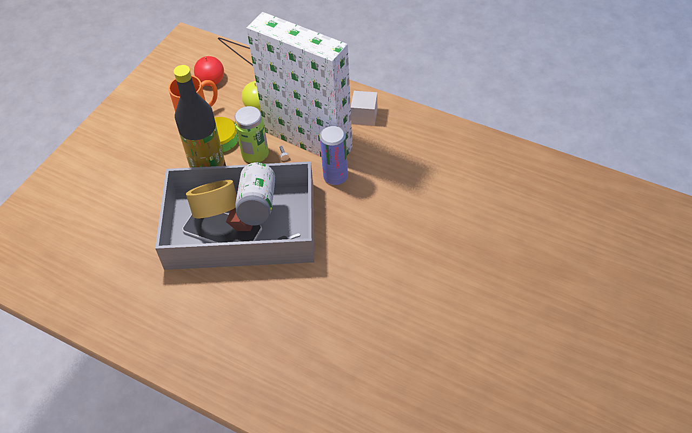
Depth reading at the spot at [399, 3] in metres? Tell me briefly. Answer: About 3.41 m from the camera.
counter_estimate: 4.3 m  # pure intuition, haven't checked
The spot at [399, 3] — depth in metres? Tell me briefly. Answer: Maybe 3.41 m.
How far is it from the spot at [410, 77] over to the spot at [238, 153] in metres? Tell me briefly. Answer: About 1.53 m, straight-line.
